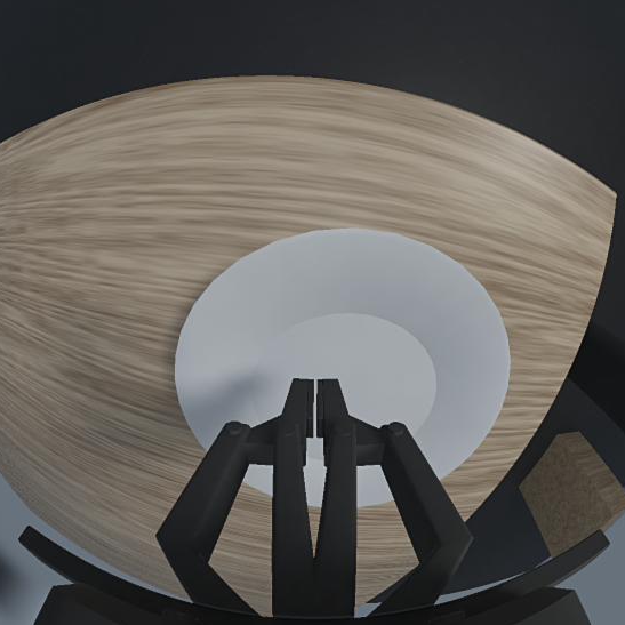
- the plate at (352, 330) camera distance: 13.2 centimeters
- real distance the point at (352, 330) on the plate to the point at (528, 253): 10.3 centimeters
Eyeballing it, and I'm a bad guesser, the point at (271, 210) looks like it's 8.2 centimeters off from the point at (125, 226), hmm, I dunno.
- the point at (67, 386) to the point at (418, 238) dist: 28.2 centimeters
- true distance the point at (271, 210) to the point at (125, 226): 8.3 centimeters
